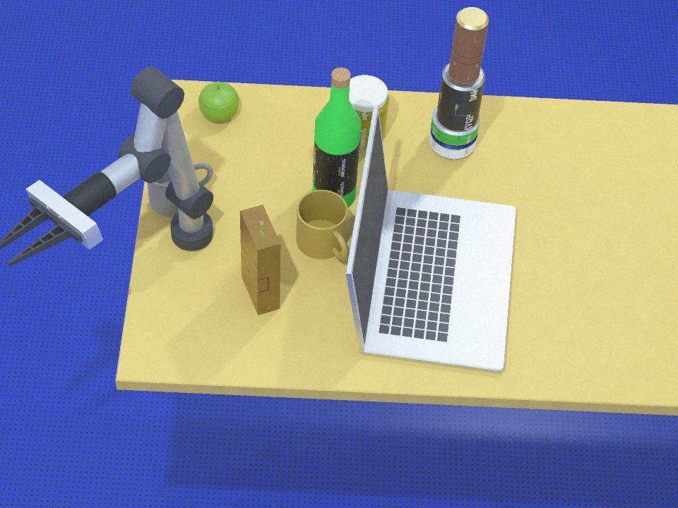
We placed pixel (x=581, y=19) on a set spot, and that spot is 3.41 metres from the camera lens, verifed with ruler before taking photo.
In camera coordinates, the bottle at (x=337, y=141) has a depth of 2.04 metres.
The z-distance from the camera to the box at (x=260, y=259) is 1.94 metres.
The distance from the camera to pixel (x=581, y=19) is 3.41 metres.
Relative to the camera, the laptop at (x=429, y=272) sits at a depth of 2.09 metres.
